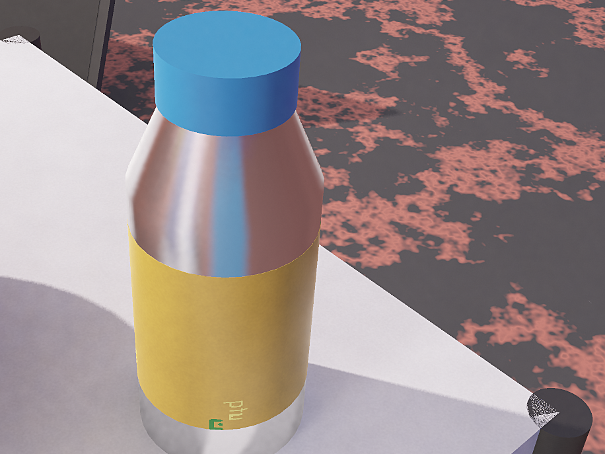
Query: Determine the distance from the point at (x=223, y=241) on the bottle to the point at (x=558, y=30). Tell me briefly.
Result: Straight line: 908mm.
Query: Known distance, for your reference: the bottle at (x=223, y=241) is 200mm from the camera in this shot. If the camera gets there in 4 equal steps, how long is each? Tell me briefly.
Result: Going by the figure you gave, it's 50mm.
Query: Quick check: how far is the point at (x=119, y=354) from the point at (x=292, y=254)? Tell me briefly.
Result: I get 89mm.
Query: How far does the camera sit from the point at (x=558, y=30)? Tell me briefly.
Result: Depth: 1055mm.
